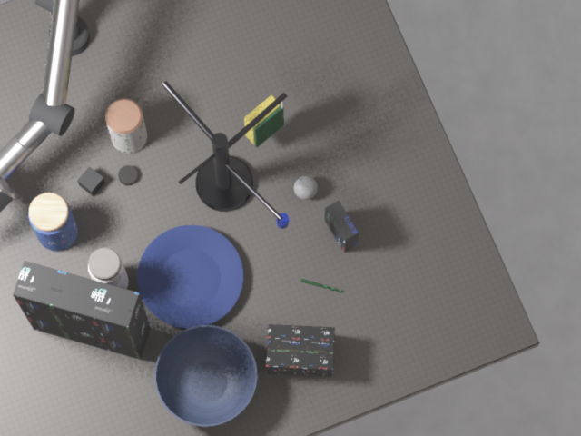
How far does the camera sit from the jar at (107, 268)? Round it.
Roughly 11 feet.
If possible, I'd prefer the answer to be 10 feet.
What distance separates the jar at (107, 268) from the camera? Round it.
Roughly 11 feet.
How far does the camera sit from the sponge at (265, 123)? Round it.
Roughly 11 feet.
